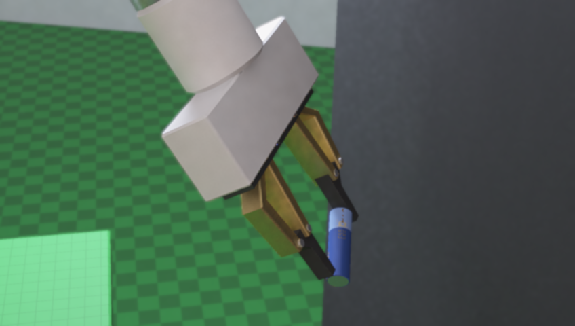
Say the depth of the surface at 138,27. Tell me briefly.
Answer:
Looks like 3293 mm.
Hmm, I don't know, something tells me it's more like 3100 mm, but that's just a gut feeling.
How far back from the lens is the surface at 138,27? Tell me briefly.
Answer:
Maybe 3293 mm.
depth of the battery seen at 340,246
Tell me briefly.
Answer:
About 566 mm.
